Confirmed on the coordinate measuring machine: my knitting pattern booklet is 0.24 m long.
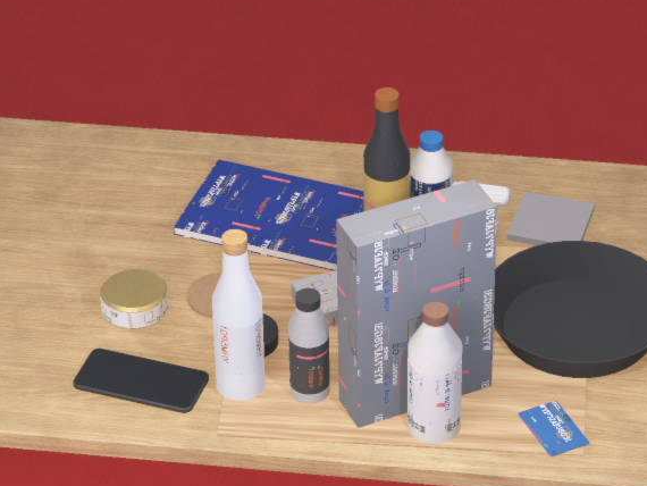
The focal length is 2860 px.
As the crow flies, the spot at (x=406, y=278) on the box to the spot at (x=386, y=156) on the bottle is 0.32 m.
